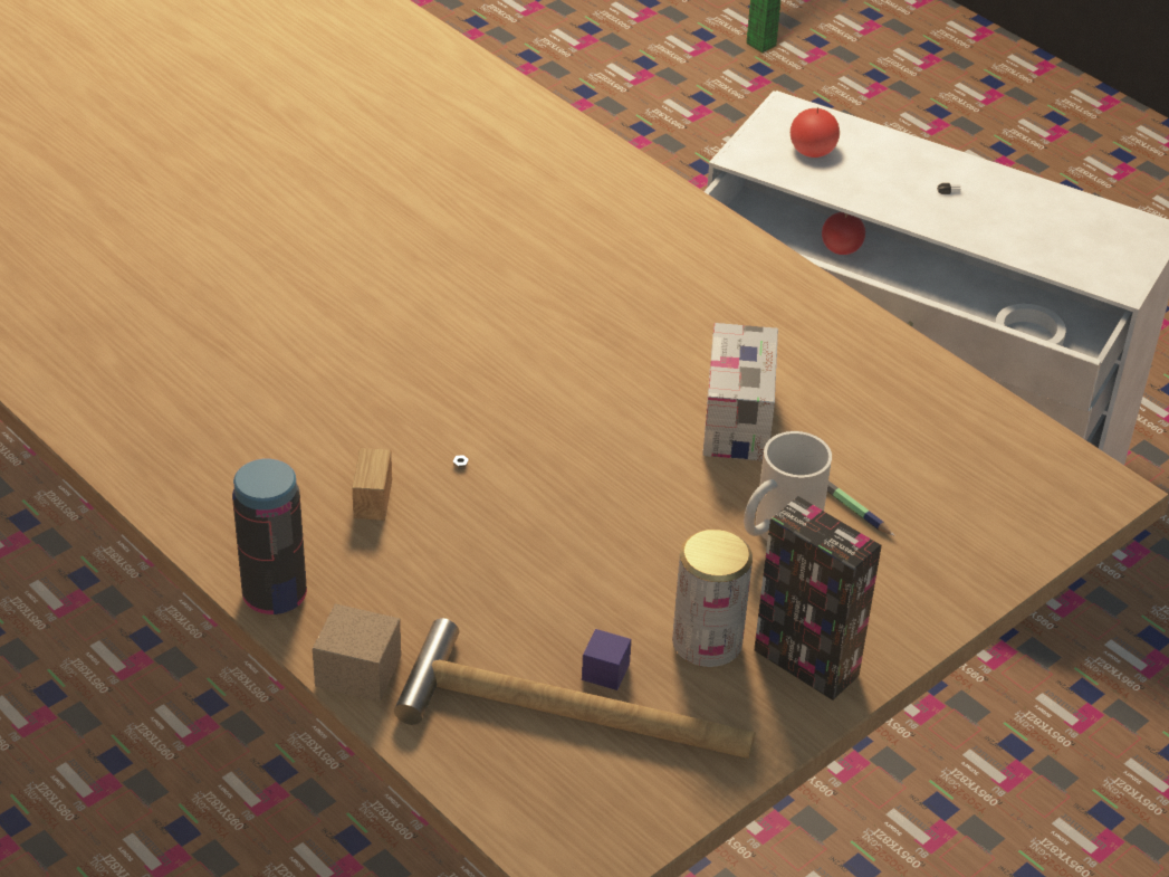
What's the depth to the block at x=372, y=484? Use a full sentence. The distance from the camera to the block at x=372, y=484 is 2.2 m.
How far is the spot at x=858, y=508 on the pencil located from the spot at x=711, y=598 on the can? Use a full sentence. The straight-line distance between the spot at x=858, y=508 on the pencil and the spot at x=711, y=598 on the can is 0.28 m.
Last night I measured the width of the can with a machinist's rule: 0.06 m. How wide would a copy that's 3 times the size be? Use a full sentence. Going by the figure you gave, it's 0.18 m.
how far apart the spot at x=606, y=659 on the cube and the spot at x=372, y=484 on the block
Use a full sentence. The Euclidean distance from the spot at x=606, y=659 on the cube to the spot at x=372, y=484 on the block measures 0.3 m.
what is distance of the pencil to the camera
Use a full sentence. Measured from the camera, the pencil is 2.12 m away.
